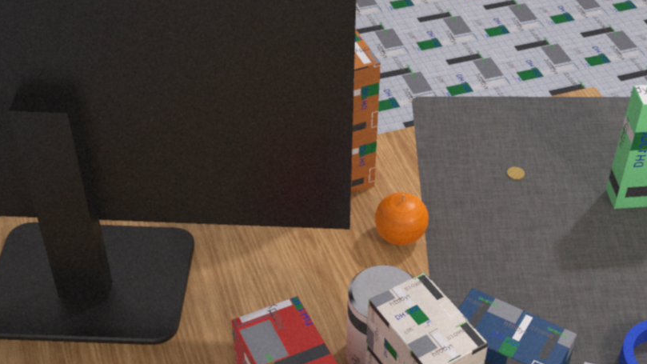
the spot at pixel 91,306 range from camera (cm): 116.6
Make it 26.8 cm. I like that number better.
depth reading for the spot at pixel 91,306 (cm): 116.6
